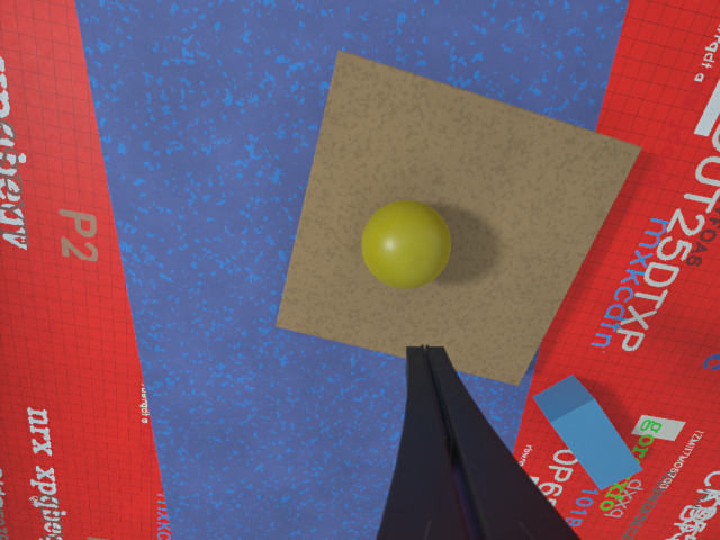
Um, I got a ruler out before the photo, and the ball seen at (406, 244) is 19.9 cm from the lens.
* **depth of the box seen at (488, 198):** 24.5 cm
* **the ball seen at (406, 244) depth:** 19.9 cm
